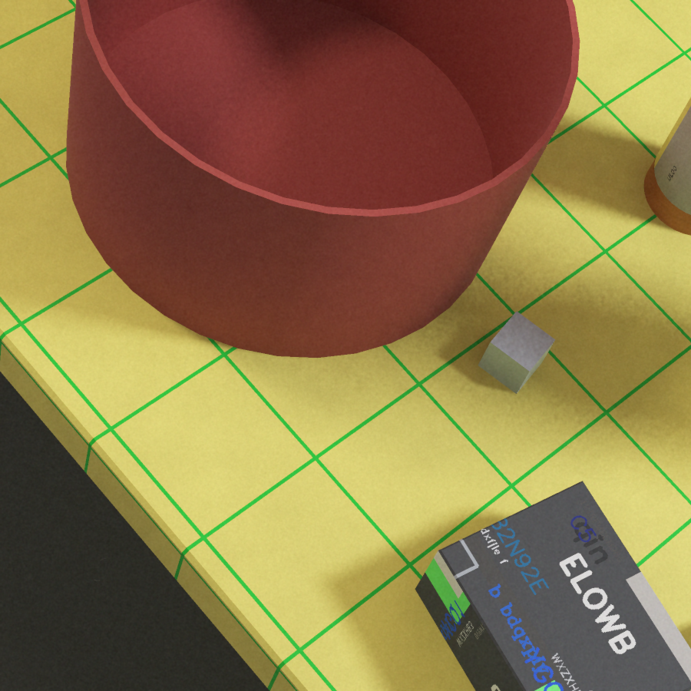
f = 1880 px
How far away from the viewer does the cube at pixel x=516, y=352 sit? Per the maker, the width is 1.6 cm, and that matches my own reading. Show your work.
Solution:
True size = 1.6 cm (your figure)
Edges: (495, 336), (537, 368)
Size in the image = sqrt((537 - 495)**2 + (368 - 336)**2) = 53 px
Distance from the camera = focal length * true size / size in the image = 1880 * 1.6 / 53 = 56.8 cm
